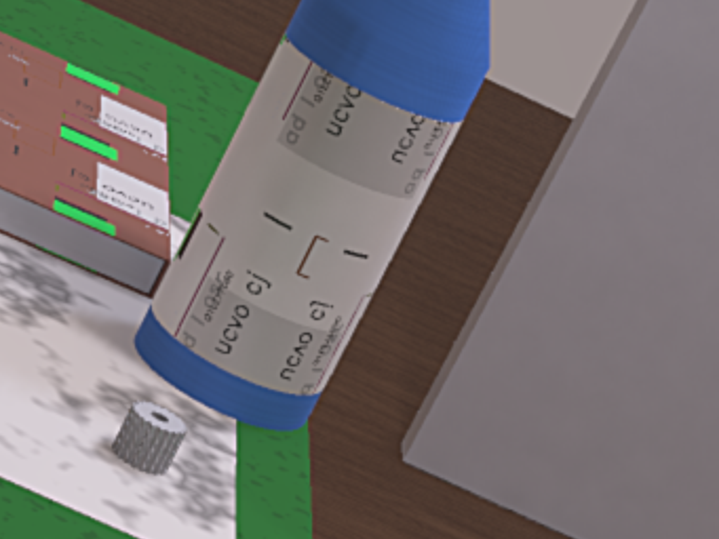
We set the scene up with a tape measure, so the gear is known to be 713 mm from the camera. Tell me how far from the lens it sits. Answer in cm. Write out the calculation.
Distance from the camera ~ 71.3 cm (from the question)
No estimate is needed, so the answer is 71.3 cm.
